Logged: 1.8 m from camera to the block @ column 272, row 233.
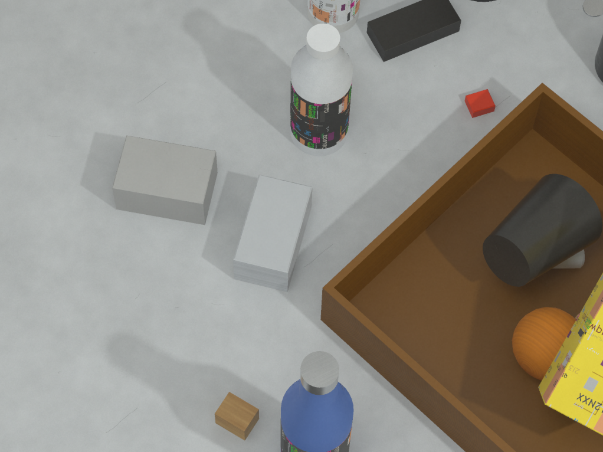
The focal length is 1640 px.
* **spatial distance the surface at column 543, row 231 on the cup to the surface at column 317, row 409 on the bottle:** 0.3 m
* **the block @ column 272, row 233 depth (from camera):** 1.8 m
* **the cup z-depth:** 1.7 m
